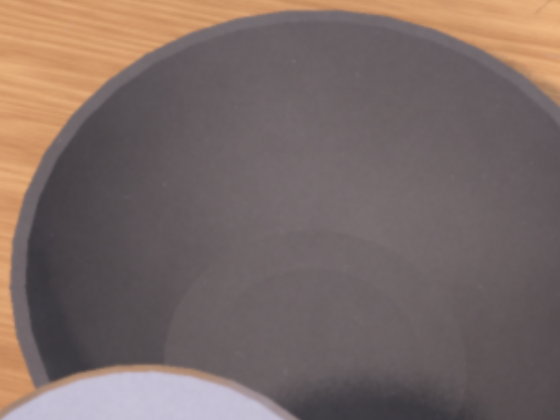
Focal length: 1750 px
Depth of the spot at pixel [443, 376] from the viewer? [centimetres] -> 37.4 cm
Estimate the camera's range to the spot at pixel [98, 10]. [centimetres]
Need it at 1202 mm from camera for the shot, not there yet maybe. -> 42.8 cm
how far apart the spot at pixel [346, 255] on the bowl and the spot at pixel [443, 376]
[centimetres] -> 3.6 cm
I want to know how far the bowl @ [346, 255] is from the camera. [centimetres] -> 38.9 cm
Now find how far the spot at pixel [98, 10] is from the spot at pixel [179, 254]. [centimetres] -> 7.8 cm
